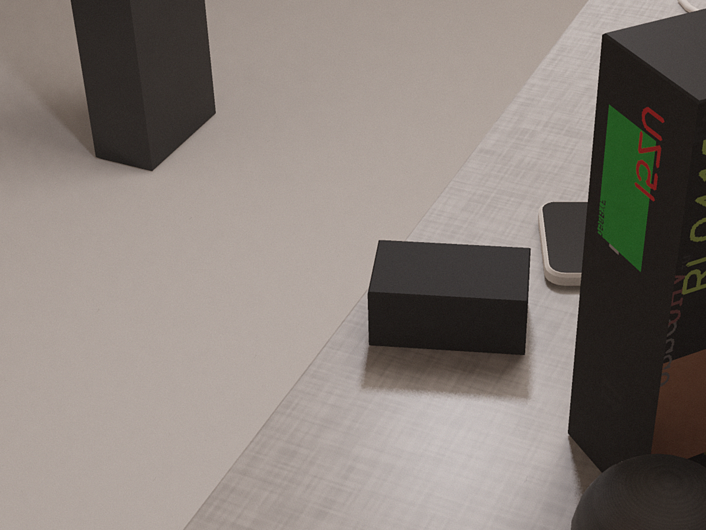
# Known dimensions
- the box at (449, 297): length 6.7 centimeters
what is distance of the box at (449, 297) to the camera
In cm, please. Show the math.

Physical size ≈ 6.7 cm (your figure)
Edge pixels: (367, 292), (528, 301)
Apparent size = √((528 - 367)² + (301 - 292)²) = 161 px
Focal length ≈ 1370 px
Depth = focal length × physical size / apparent size = 1370 × 6.7 / 161 = 57.0 cm
